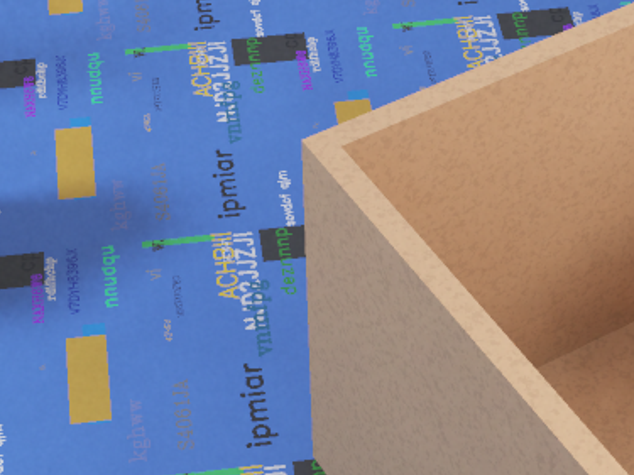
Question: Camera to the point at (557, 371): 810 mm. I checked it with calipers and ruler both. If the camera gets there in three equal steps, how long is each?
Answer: 270 mm

